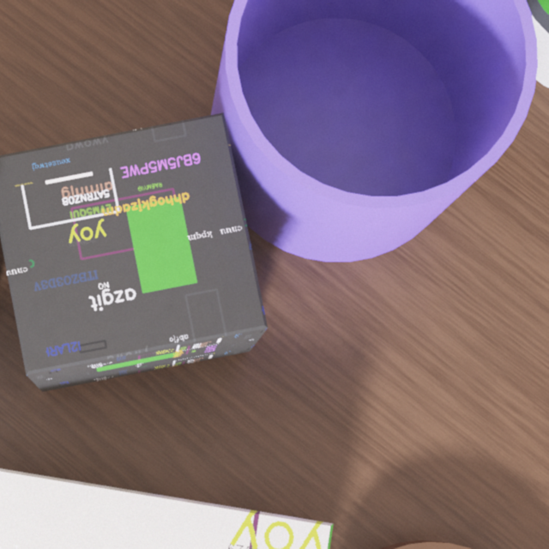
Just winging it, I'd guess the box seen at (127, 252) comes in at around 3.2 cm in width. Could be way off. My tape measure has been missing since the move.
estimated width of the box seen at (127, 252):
6.5 cm
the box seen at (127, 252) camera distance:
47.3 cm
